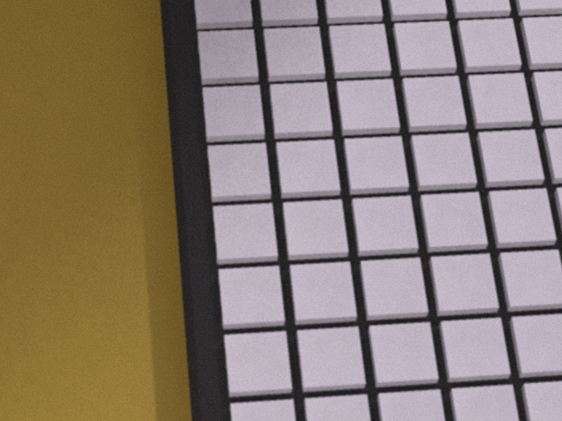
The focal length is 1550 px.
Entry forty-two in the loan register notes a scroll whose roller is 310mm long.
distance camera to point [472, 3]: 456mm
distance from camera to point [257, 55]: 446mm
